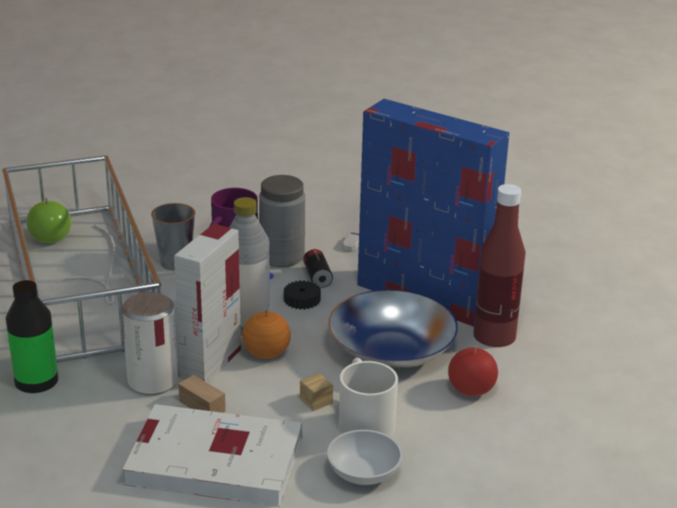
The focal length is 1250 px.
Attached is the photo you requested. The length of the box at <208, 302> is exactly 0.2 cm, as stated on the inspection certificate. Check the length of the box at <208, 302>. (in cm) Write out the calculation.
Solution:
0.2 cm can't be right, so I'll go by the picture.
Depth ≈ 162.9 cm
Edges: (205, 230), (209, 380)
Span in the image = √((209 - 205)² + (380 - 230)²) = 150 px
True span = depth × span in the image / focal length = 162.9 × 150 / 1250 = 19.5 cm
